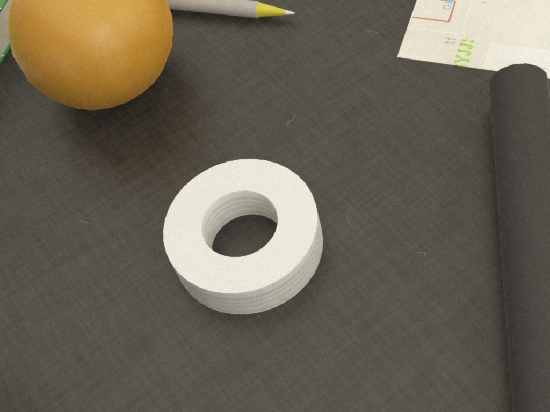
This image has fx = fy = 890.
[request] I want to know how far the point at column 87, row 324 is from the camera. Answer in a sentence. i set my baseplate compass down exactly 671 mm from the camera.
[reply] The point at column 87, row 324 has a depth from the camera of 372 mm.
